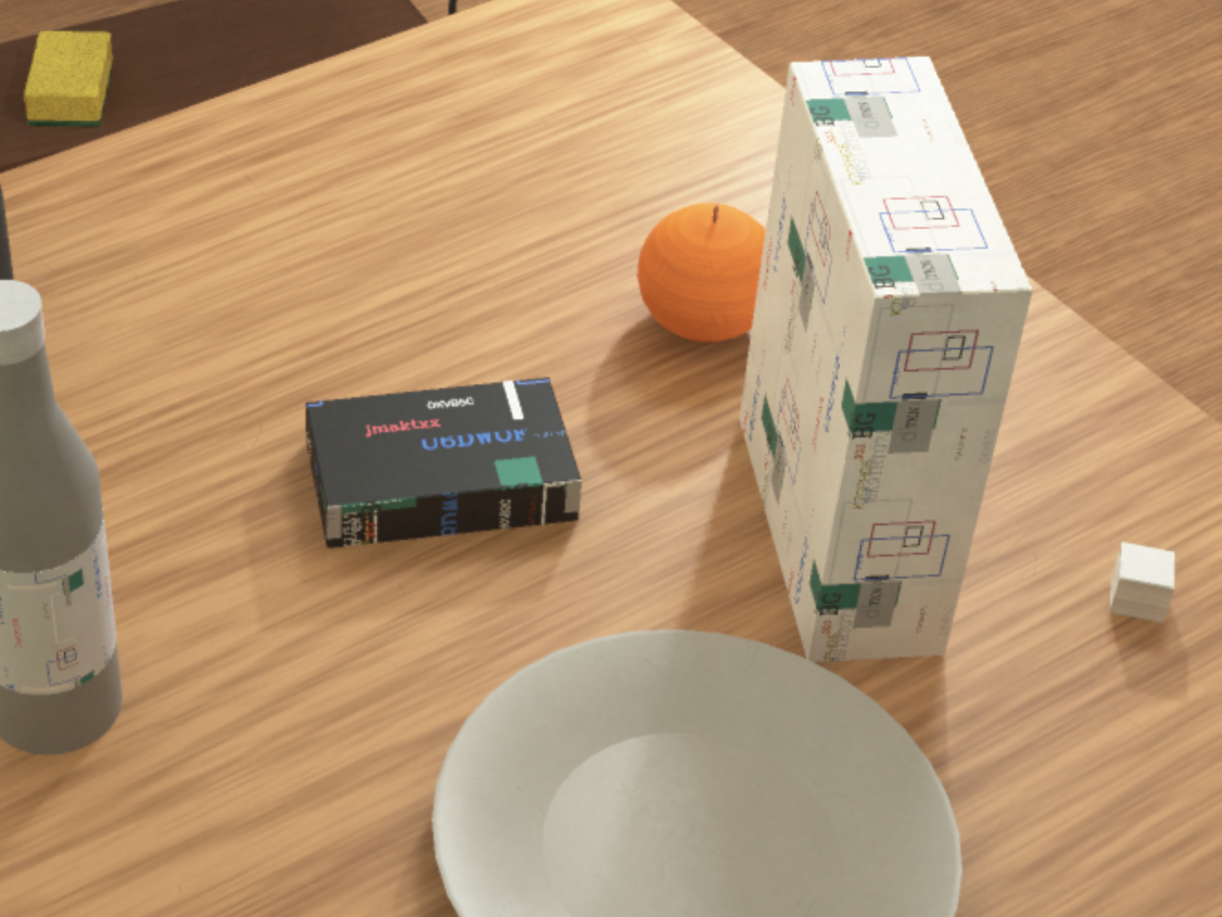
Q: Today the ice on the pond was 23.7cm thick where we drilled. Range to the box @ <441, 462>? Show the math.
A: Physical size: about 12.3 cm
Endpoints: (313, 475), (570, 447)
Size in the image = sqrt((570 - 313)^2 + (475 - 447)^2) = 259 px
Focal length: about 2370 px
Depth = focal length * physical size / size in the image = 2370 * 12.3 / 259 = 112.6 cm
